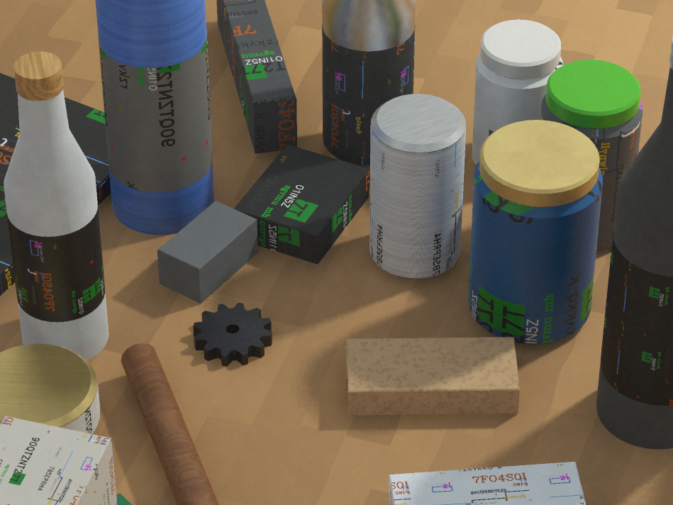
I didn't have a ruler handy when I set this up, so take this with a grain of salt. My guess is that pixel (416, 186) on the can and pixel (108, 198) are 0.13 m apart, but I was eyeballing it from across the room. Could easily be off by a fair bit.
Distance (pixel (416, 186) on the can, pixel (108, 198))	0.26 m.
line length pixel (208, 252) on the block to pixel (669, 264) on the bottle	0.36 m.
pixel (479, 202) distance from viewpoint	1.55 m.
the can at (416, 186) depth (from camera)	1.6 m.
